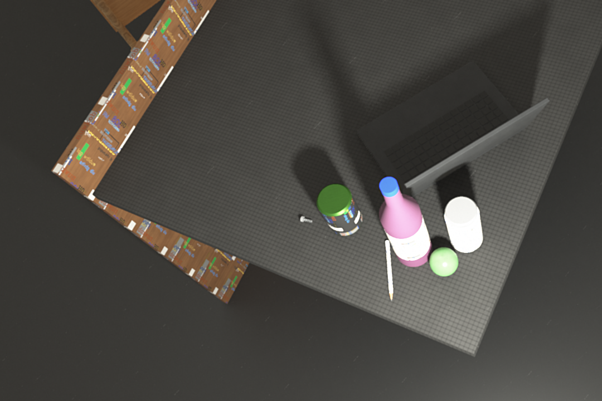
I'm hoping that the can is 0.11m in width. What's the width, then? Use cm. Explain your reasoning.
Depth: about 138.8 cm
Edges: (324, 217), (355, 201)
Apparent span = sqrt((355 - 324)^2 + (217 - 201)^2) = 35 px
Focal length: about 690 px
Real span = depth * apparent span / focal length = 138.8 * 35 / 690 = 7.0 cm
